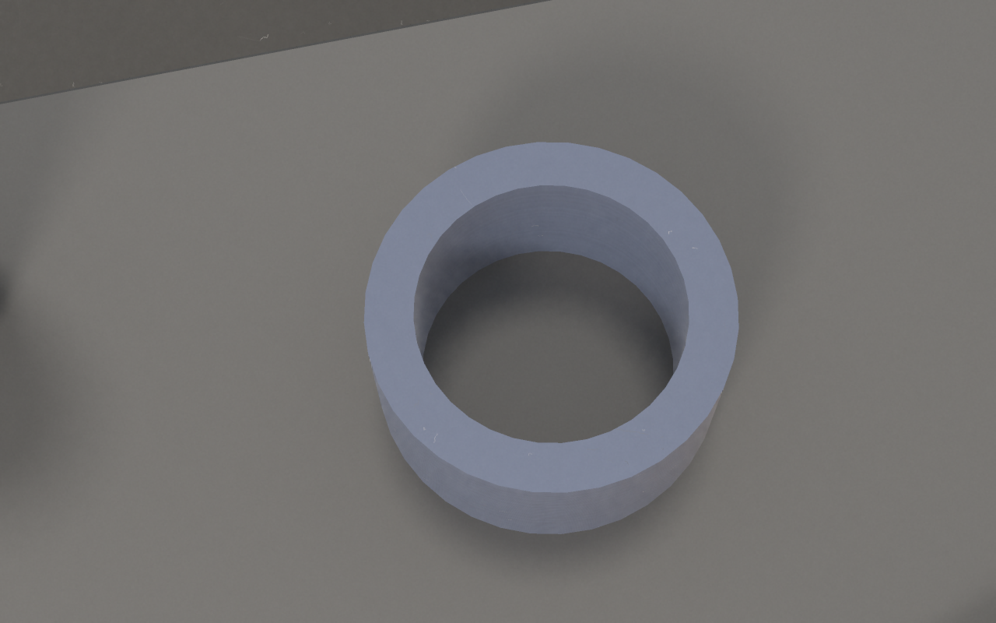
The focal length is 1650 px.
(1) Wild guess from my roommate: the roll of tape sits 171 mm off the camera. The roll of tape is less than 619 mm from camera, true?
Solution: Yes
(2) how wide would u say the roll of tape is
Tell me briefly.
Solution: roughly 102 mm
